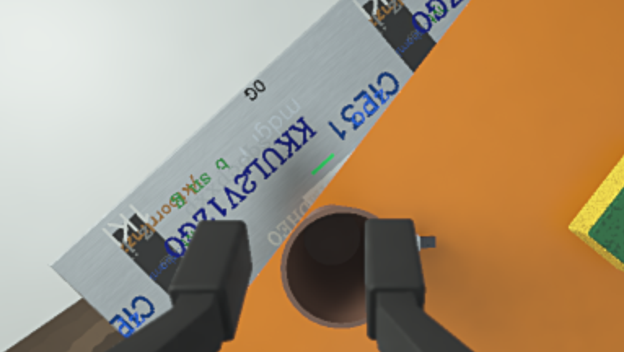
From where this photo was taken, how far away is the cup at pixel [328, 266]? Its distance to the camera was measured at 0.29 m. Depth: 0.29 m.
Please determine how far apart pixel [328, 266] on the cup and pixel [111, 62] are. Straight line: 0.712 m.
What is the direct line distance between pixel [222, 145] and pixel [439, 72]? Straight line: 0.128 m.
